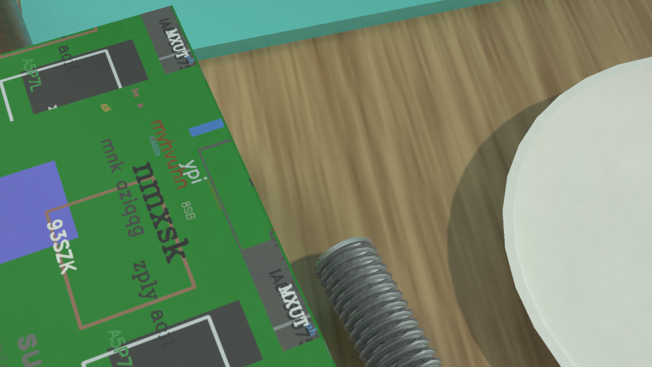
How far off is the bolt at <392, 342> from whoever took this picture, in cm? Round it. around 23 cm
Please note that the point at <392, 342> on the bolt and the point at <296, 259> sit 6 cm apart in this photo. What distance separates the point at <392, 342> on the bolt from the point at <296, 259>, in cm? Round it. 6 cm
